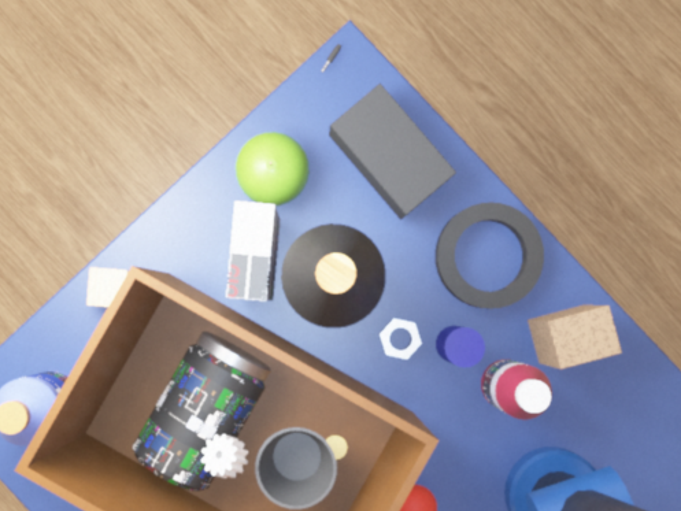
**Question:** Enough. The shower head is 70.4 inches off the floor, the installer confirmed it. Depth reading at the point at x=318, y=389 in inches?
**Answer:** Depth: 41.2 inches.

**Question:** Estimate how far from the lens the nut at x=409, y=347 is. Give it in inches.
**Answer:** Roughly 40.8 inches from the viewpoint.

